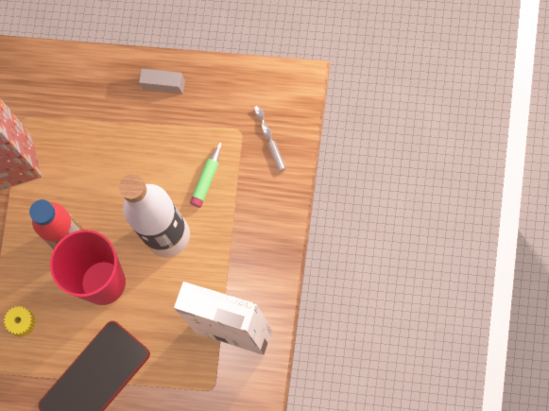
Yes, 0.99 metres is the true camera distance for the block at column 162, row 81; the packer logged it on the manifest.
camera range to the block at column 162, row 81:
0.99 metres
